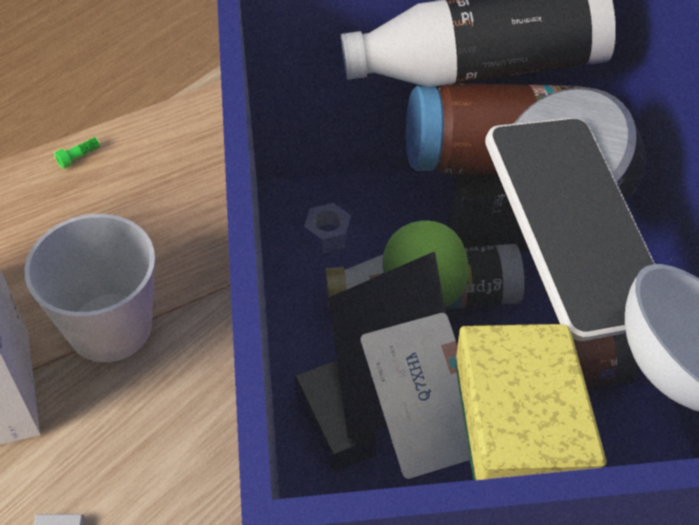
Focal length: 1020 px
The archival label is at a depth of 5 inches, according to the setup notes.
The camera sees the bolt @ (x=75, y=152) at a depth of 32.5 inches.
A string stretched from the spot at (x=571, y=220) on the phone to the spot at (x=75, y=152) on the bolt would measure 17 inches.
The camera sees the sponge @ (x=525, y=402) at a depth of 19.8 inches.
